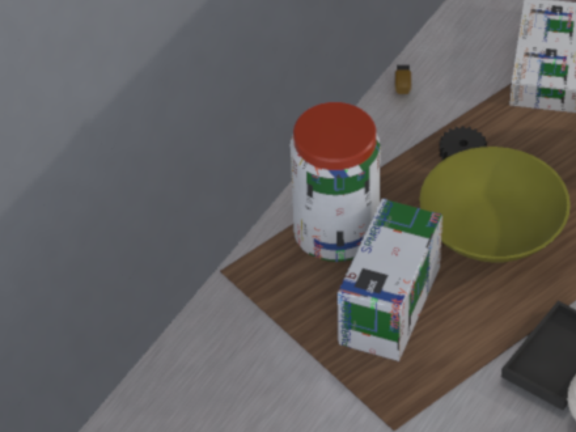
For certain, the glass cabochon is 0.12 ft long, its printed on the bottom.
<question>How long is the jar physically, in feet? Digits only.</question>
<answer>0.5</answer>
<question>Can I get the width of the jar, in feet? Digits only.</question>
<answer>0.3</answer>
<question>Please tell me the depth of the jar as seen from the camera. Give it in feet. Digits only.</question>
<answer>6</answer>
